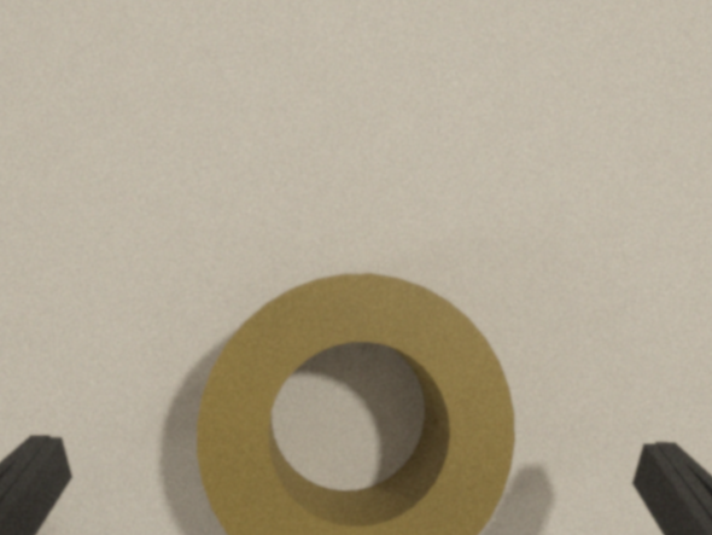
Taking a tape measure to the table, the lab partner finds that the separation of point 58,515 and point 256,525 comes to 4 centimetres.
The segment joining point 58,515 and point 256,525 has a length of 4 centimetres.
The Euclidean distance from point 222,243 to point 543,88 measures 7 centimetres.
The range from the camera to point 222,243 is 10 centimetres.
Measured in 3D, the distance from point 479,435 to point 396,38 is 8 centimetres.
